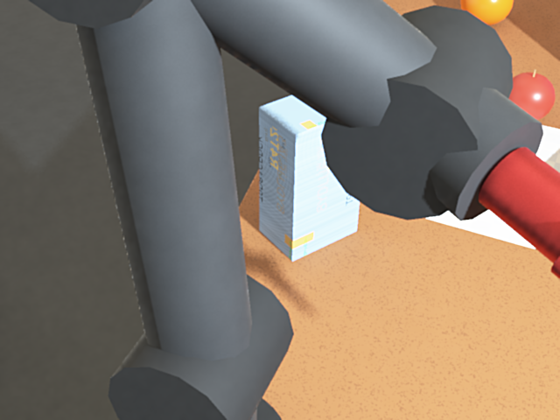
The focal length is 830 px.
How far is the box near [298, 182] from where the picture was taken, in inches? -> about 33.7 inches
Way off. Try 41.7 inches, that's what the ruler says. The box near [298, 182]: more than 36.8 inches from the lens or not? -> yep
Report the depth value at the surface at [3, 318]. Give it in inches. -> about 90.3 inches
